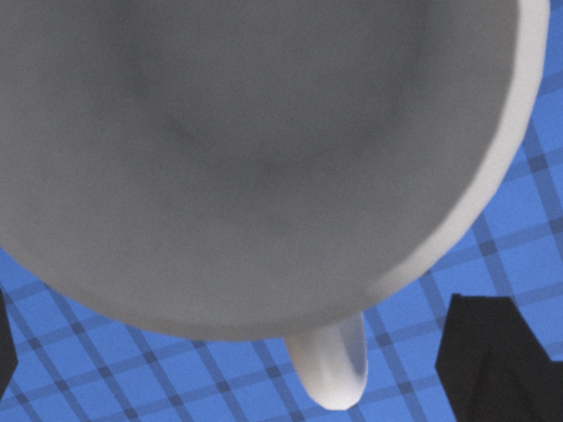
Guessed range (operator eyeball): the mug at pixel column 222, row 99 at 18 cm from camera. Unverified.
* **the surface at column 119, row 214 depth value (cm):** 10.8
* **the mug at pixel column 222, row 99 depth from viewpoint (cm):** 15.7
